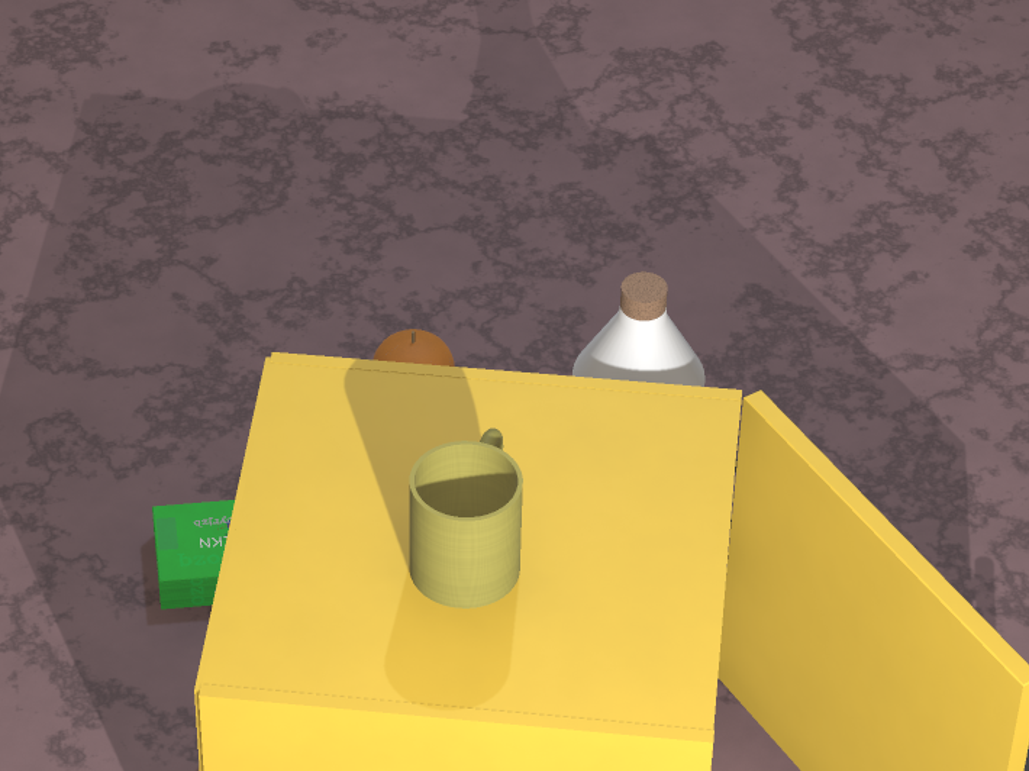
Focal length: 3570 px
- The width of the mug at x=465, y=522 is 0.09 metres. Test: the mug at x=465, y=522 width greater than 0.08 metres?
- Yes
